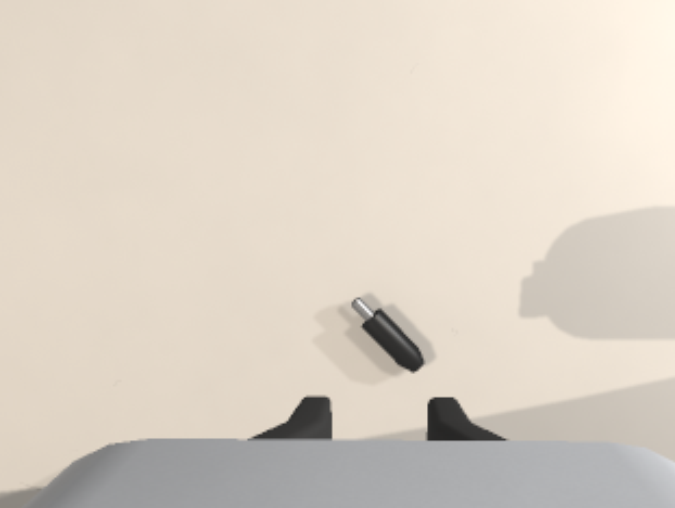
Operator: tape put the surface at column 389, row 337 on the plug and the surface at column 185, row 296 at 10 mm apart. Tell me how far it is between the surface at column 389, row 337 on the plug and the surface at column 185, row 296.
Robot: About 10 cm, going by the photo. Is 10 mm a typo?
